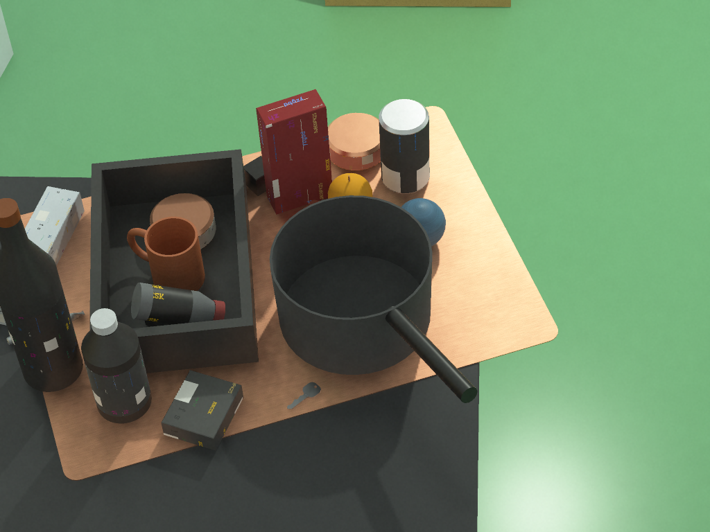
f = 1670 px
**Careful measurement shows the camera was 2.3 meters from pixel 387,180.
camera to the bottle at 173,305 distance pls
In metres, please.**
2.09

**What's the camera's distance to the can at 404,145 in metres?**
2.23

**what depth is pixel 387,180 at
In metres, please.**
2.3

